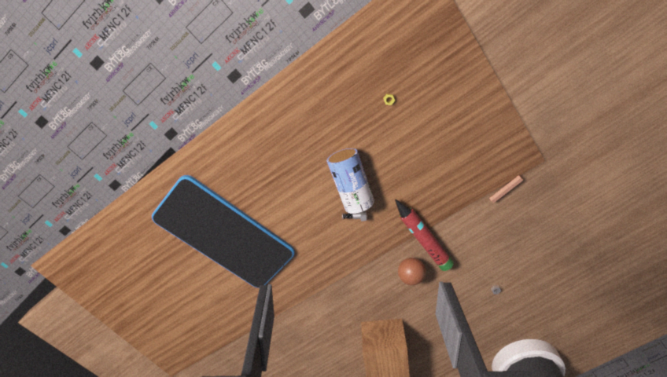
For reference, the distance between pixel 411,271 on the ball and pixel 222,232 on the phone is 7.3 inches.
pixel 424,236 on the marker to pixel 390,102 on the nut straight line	5.2 inches
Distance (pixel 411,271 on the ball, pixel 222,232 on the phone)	7.3 inches
